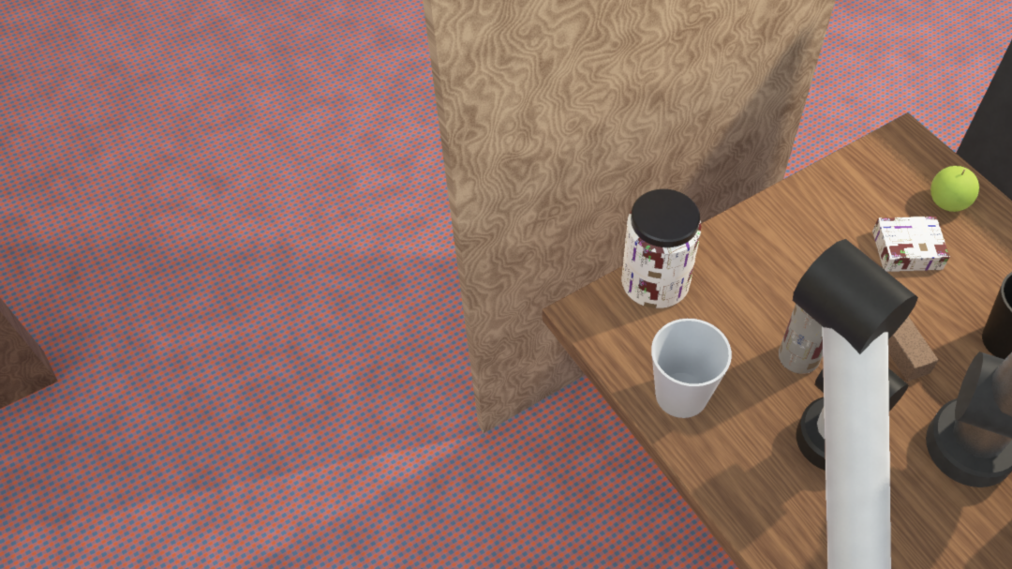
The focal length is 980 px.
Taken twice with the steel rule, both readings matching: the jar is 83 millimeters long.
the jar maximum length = 83 millimeters
